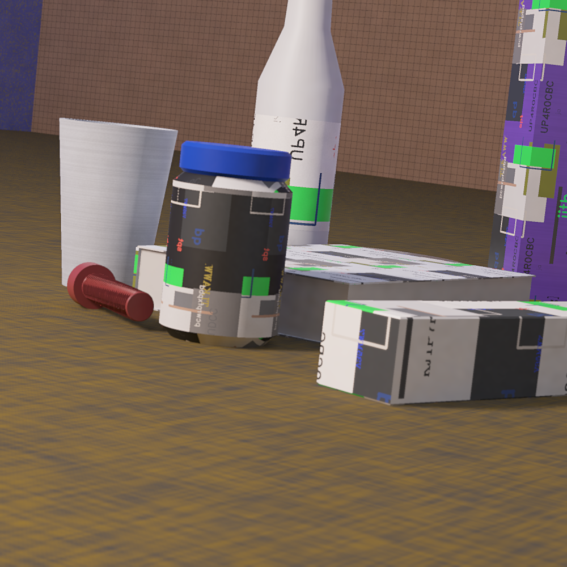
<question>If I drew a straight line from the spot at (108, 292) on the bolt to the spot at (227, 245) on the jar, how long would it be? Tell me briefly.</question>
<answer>Estimated: 8.9cm.</answer>
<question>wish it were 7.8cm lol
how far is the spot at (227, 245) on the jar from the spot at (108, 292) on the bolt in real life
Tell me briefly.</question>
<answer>Around 8.9cm.</answer>
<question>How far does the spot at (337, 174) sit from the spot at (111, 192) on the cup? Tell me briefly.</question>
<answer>The distance is about 256.9cm.</answer>
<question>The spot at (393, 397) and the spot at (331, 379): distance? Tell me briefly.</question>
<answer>The distance is about 3.7cm.</answer>
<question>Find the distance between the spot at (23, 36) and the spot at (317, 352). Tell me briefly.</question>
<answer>357.9cm or so.</answer>
